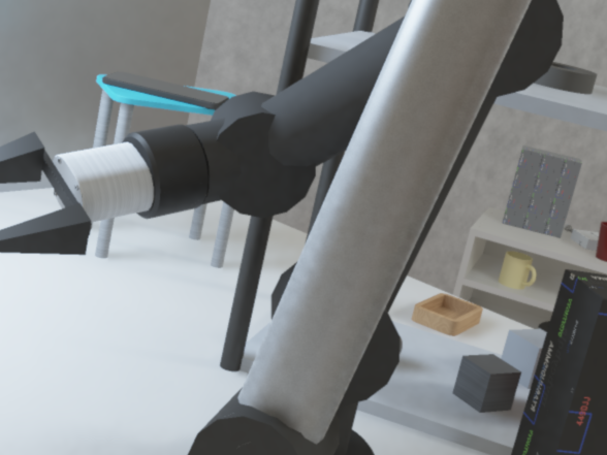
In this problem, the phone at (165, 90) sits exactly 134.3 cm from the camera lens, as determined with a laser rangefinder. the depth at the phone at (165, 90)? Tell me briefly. 134.3 cm, going by the figure you gave.
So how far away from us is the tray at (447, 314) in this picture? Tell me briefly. 142.4 cm from the camera.
